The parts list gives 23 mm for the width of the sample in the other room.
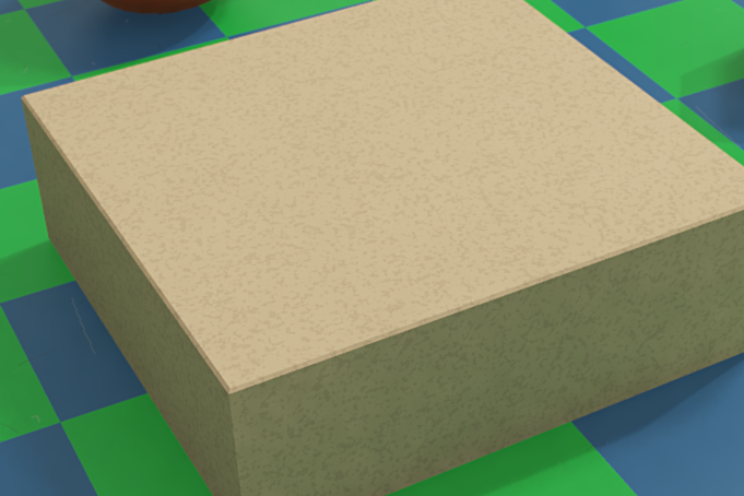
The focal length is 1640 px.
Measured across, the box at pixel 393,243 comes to 167 mm.
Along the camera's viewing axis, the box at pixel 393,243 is 410 mm out.
